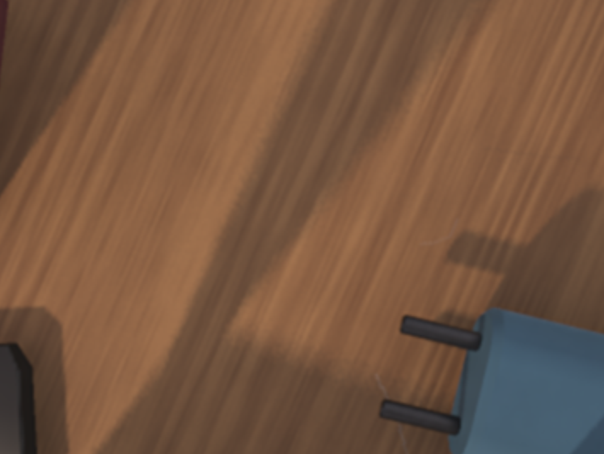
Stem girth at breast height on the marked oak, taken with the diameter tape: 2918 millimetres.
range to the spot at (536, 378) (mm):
134
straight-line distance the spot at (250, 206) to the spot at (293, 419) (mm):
51
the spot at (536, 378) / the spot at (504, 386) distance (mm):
7
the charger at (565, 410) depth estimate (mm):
133
